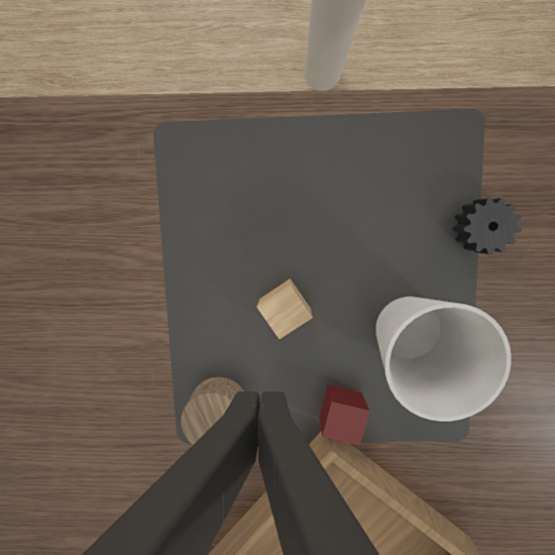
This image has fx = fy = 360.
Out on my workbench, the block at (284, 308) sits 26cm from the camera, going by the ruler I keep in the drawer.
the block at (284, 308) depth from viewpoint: 26cm
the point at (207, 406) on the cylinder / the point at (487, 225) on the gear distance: 24cm
